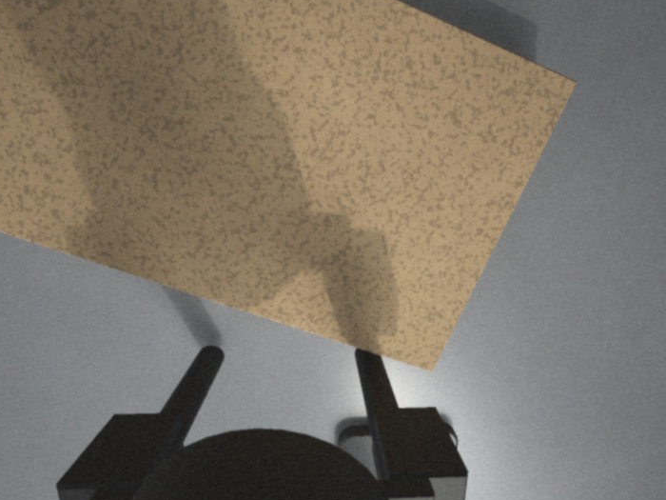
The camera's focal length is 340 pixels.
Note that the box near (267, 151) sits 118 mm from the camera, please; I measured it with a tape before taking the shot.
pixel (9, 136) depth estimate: 114 mm
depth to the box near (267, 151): 118 mm
